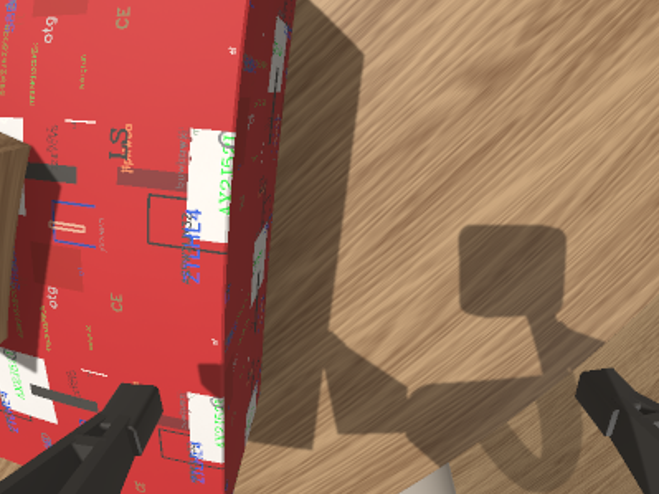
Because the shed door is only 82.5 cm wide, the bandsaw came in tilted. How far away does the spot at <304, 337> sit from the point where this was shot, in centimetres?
Estimated at 25.2 cm.
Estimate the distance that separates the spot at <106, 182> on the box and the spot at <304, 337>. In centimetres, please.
roughly 14.9 cm
